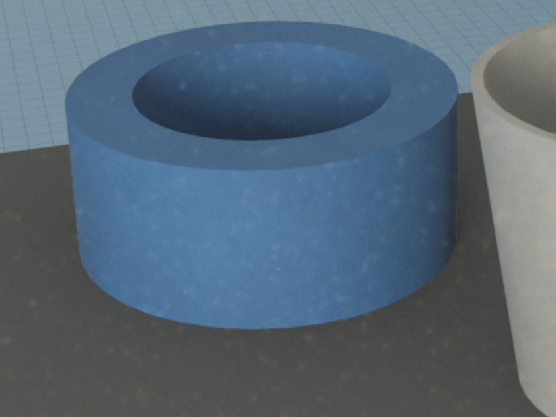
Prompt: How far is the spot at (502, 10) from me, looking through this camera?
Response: 260 centimetres

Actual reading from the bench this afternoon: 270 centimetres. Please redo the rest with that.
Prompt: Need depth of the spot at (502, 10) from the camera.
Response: 270 centimetres

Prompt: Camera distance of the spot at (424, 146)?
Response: 48.3 centimetres

